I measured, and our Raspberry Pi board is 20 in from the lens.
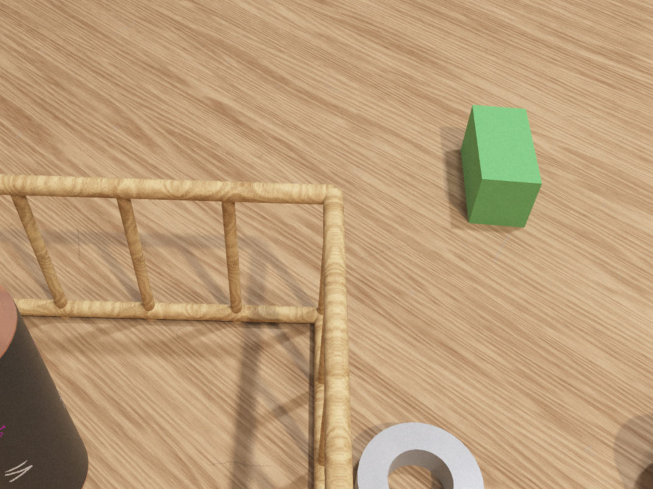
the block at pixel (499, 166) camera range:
17.7 in
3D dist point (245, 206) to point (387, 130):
5.4 in
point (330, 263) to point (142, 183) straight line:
4 in
